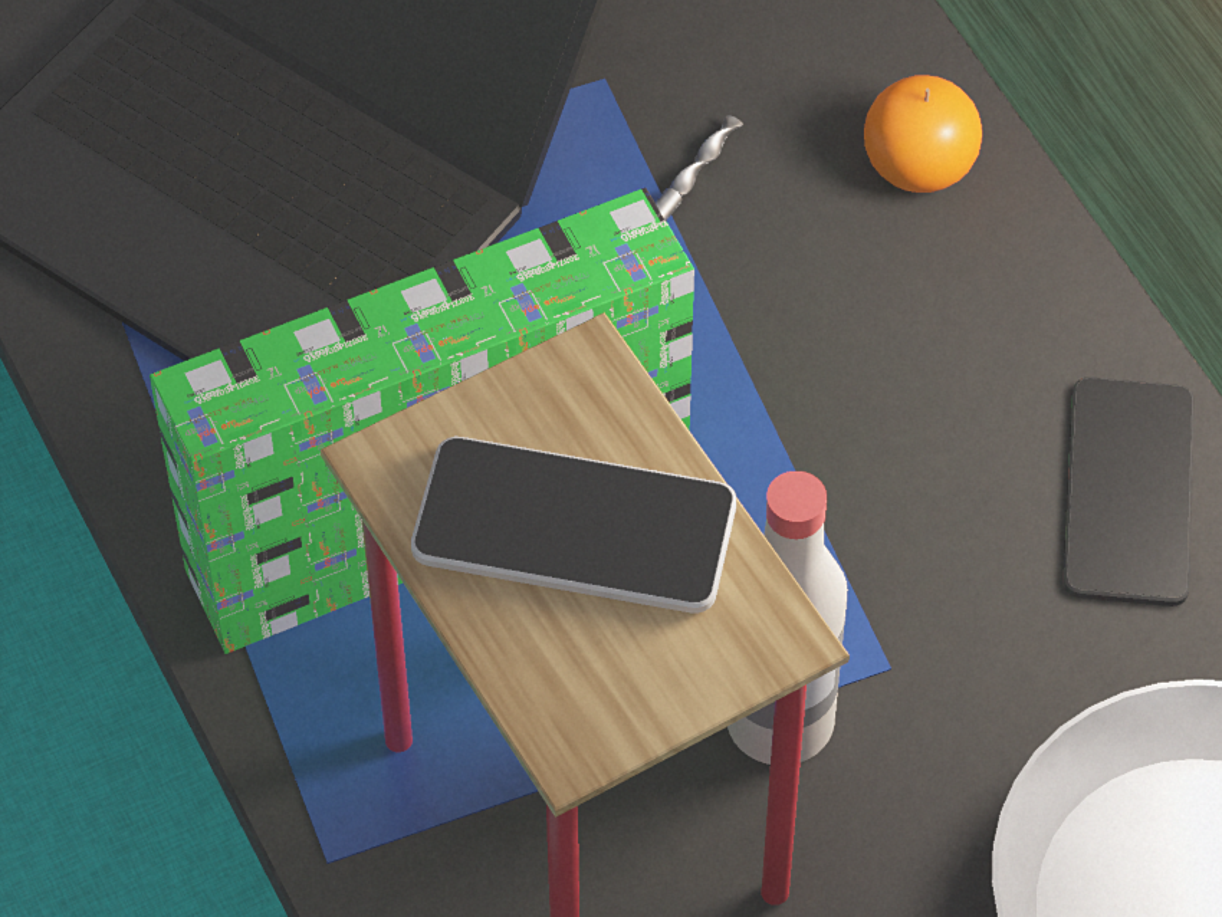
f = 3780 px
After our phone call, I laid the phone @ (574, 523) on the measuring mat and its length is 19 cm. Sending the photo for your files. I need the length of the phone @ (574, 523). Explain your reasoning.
Actual size ≈ 19.0 cm, as given
There's nothing to calculate: the length is 19.0 cm.
